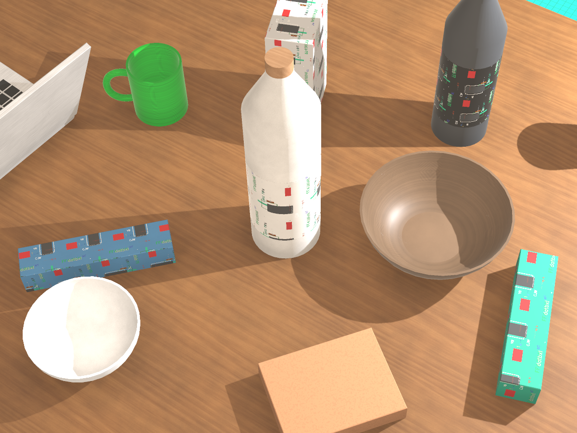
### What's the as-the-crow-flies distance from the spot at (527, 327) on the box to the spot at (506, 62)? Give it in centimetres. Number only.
45.9

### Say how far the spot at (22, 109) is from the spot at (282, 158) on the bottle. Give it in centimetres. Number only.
33.6

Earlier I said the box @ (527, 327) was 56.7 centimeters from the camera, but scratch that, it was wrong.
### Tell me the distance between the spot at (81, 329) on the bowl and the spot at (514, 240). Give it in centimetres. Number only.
54.7

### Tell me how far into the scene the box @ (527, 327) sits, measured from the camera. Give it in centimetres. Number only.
117.7

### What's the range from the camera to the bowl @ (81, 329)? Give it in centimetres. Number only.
122.6

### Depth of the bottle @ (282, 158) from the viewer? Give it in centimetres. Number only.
112.1

